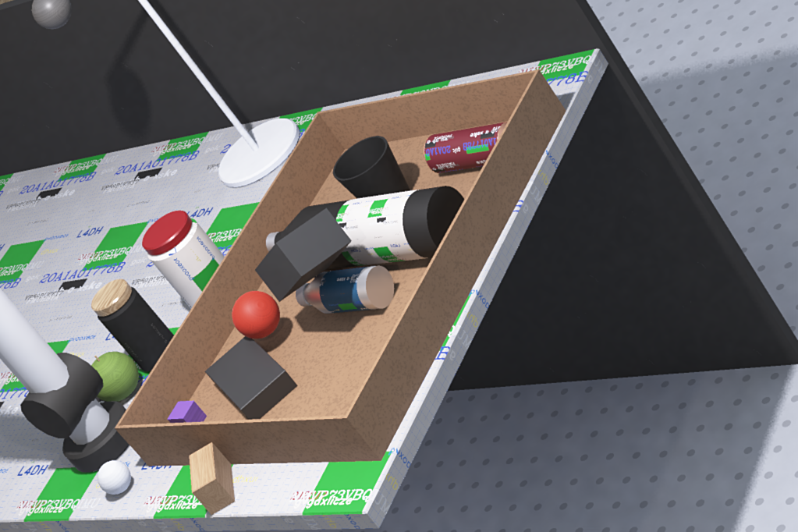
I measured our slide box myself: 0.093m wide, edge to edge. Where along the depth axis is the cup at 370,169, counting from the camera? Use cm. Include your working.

Physical size ~ 7.9 cm
Edges: (343, 185), (396, 160)
Apparent size = sqrt((396 - 343)**2 + (185 - 160)**2) = 59 px
Focal length ~ 1900 px
Distance = focal length * physical size / apparent size = 1900 * 7.9 / 59 = 254.4 cm
